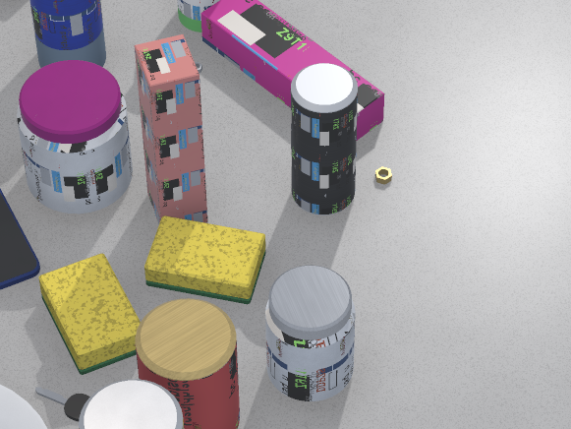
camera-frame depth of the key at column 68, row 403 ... 5.3 ft.
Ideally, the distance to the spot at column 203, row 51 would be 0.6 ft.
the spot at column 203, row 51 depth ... 6.1 ft.
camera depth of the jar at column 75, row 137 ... 5.5 ft.
